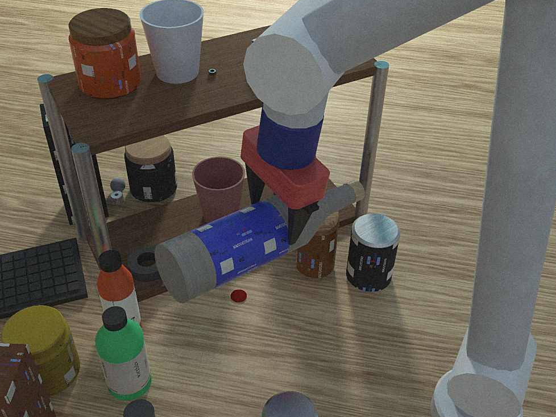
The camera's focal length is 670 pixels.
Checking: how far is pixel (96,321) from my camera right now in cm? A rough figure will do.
102 cm
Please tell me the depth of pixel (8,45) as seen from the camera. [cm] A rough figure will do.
163 cm
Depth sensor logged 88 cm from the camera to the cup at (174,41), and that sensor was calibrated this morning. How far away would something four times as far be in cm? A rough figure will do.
352 cm
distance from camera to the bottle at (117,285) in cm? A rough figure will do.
92 cm
